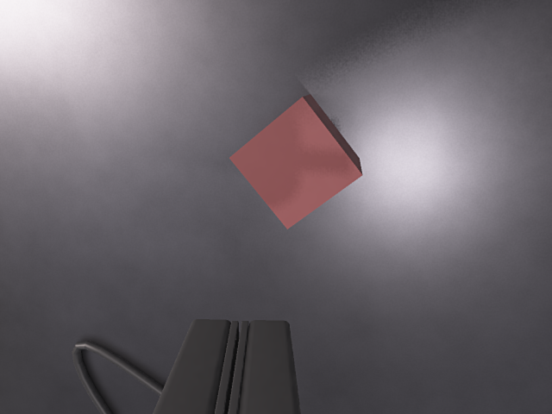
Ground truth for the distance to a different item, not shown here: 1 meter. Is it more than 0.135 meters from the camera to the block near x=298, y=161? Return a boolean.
true
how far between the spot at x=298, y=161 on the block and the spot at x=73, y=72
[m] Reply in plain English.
The distance from the spot at x=298, y=161 on the block to the spot at x=73, y=72 is 0.147 meters.
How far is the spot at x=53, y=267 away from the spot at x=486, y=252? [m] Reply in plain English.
From the spot at x=53, y=267 to the spot at x=486, y=252 it is 0.272 meters.
